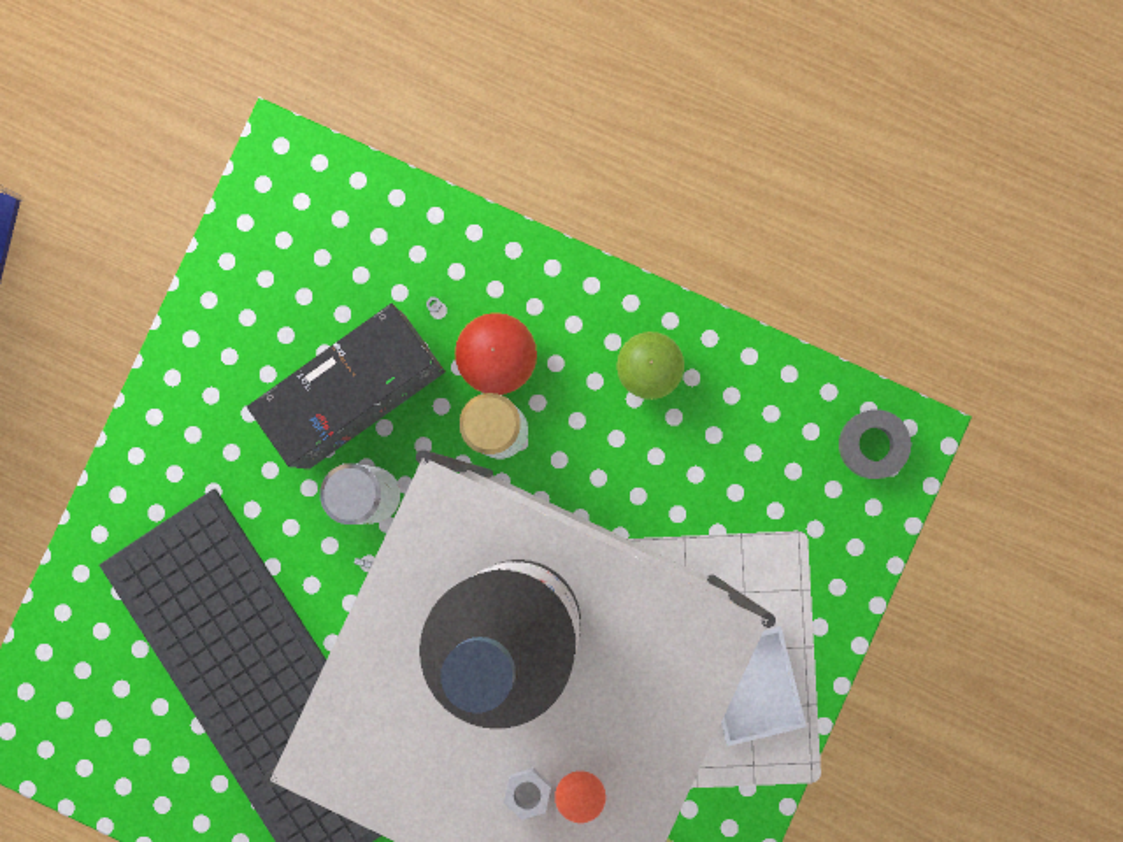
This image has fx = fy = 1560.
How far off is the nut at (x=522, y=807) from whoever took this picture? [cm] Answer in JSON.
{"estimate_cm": 93}
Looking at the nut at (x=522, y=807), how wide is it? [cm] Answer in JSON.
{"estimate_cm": 2.7}
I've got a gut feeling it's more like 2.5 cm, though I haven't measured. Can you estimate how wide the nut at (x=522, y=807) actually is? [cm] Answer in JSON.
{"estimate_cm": 2.7}
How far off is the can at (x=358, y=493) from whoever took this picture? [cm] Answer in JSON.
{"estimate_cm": 134.3}
